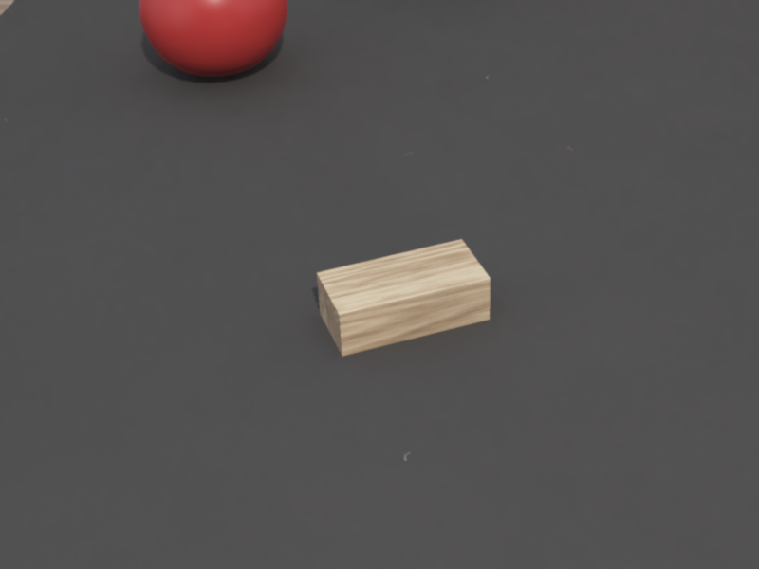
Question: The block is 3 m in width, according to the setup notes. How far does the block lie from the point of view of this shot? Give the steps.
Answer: 3 m can't be right, so I'll go by the picture.
True size ≈ 2.9 cm
Edges: (394, 254), (415, 337)
Size in pixels = √((415 - 394)² + (337 - 254)²) = 86 px
Focal length ≈ 1280 px
Depth = focal length · true size / size in pixels = 1280 · 2.9 / 86 = 43.2 cm
